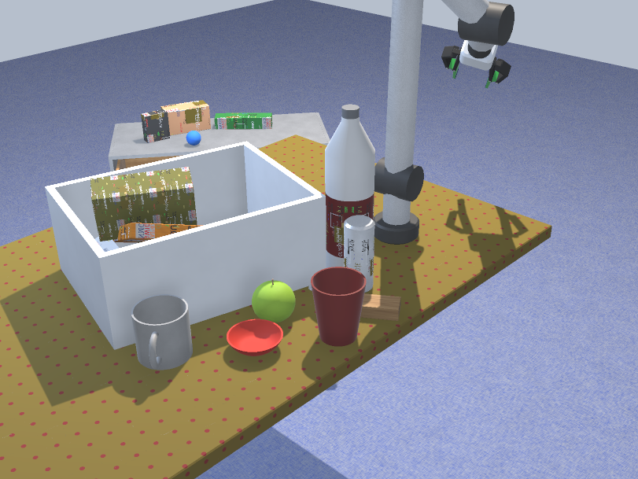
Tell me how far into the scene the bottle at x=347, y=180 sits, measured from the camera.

I'd say 140cm.

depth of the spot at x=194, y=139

I'd estimate 235cm.

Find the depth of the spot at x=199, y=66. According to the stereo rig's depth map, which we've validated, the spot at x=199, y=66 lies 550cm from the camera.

The depth is 550cm.

